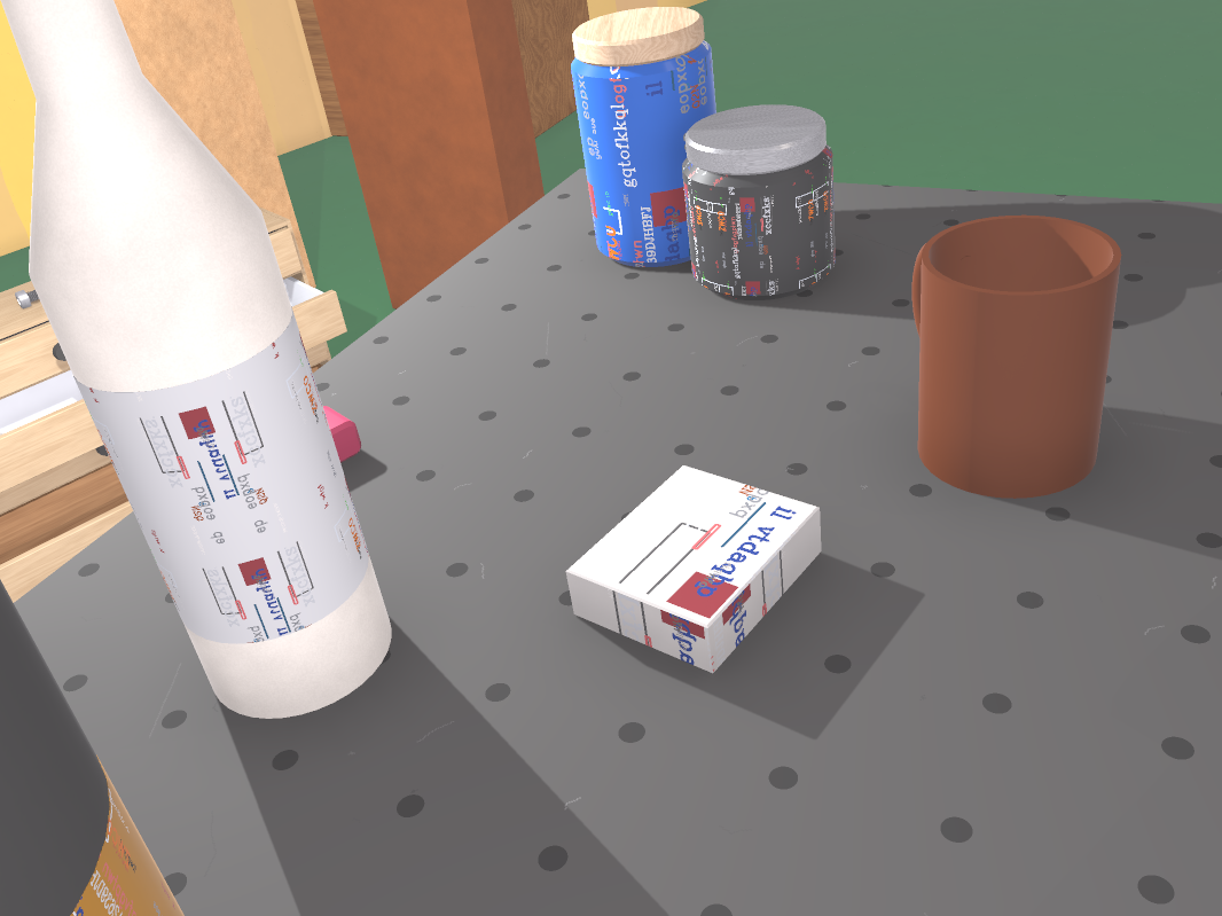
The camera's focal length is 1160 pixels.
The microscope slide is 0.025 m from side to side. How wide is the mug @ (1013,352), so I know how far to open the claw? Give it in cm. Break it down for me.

Depth ≈ 49.2 cm
Opposite edges: (919, 344), (1106, 366)
Size in the image = √((1106 - 919)² + (366 - 344)²) = 188 px
Actual size = depth · size in the image / focal length = 49.2 · 188 / 1160 = 8.0 cm
